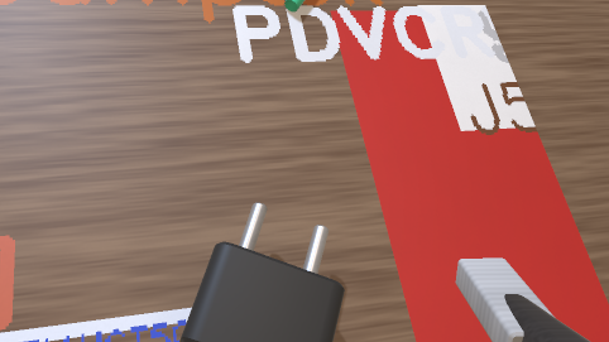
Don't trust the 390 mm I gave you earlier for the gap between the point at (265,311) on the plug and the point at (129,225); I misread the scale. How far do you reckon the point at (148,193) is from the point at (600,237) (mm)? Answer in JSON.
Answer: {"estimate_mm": 157}
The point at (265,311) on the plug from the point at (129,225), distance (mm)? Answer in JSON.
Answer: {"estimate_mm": 52}
